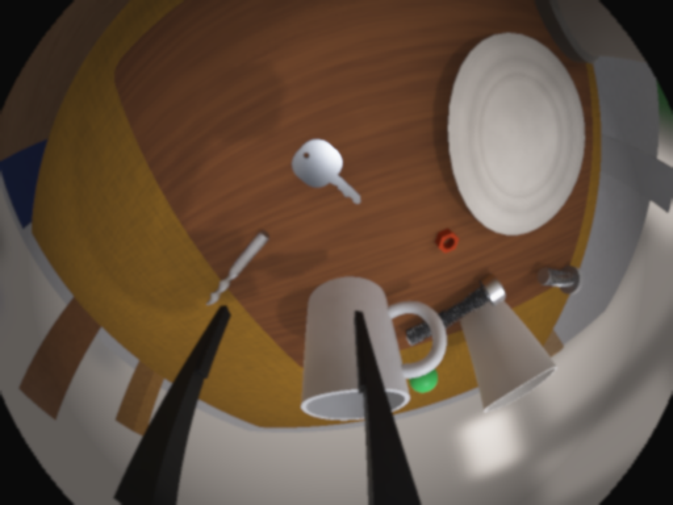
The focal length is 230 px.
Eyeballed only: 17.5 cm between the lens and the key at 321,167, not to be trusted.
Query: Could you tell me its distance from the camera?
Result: About 13.2 cm.
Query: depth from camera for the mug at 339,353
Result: About 12.8 cm.
